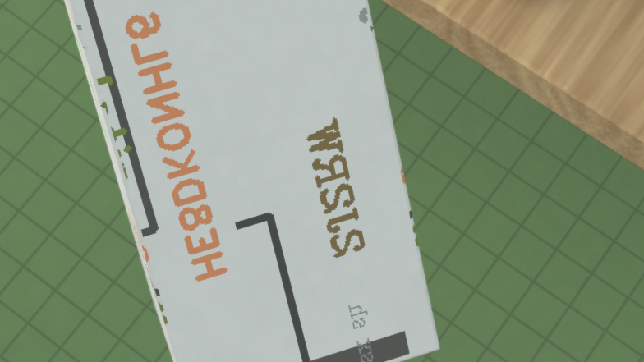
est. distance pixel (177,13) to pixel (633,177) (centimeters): 127.3
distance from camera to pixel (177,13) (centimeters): 25.8
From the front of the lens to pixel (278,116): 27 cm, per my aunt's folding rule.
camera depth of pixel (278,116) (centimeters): 27
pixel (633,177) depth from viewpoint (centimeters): 146.5
